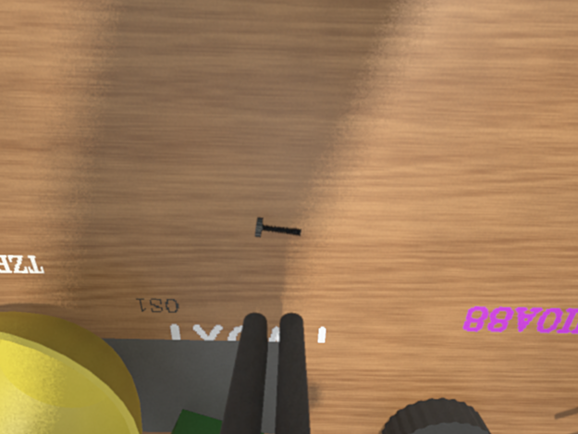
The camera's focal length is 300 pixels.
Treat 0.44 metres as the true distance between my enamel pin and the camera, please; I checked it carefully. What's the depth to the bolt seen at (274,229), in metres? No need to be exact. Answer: 0.1 metres
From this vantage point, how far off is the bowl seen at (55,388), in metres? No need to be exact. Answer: 0.13 metres
